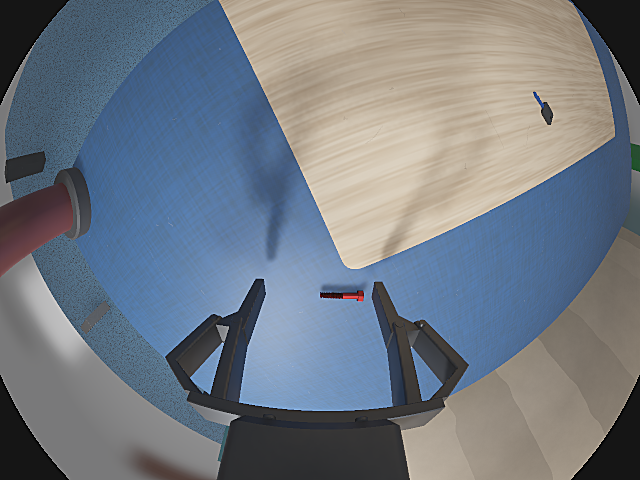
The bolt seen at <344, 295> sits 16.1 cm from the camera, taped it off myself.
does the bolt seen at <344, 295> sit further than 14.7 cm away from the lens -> yes
